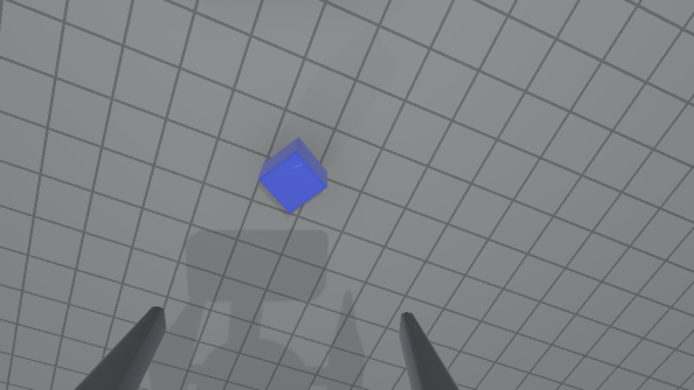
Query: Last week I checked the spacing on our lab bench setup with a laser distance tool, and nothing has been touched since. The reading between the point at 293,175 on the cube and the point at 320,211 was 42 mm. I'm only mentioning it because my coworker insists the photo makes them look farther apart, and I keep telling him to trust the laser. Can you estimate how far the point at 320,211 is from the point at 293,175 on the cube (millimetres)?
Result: 42
